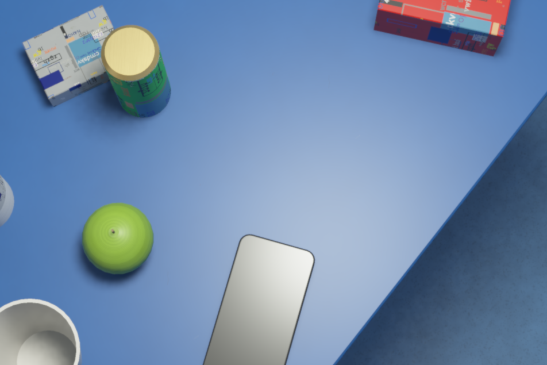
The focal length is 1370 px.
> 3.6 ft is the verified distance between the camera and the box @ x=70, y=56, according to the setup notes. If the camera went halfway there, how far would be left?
1.8 ft
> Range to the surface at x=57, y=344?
3.5 ft
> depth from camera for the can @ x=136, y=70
3.3 ft
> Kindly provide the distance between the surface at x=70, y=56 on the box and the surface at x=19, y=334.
0.7 ft
